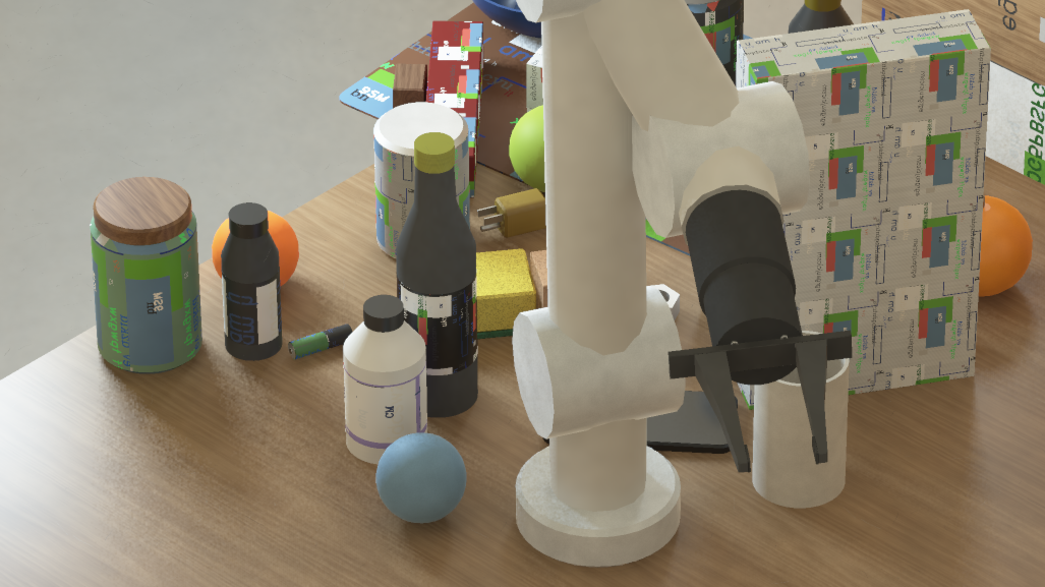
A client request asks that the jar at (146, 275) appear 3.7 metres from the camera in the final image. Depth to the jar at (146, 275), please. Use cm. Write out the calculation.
Physical span ≈ 7.9 cm
Opposite edges: (93, 278), (198, 273)
Apparent span = √((198 − 93)² + (278 − 273)²) = 105 px
Focal length ≈ 5490 px
Distance from the camera = focal length × physical span ÷ apparent span = 5490 × 7.9 ÷ 105 = 413.1 cm
